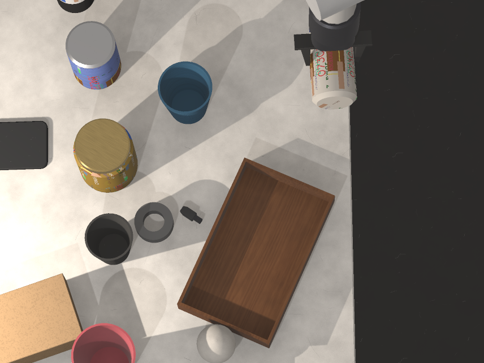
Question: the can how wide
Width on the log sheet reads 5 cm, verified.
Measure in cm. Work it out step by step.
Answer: Real size ≈ 5.0 cm (from the question)
There's nothing to calculate: the width is 5.0 cm.
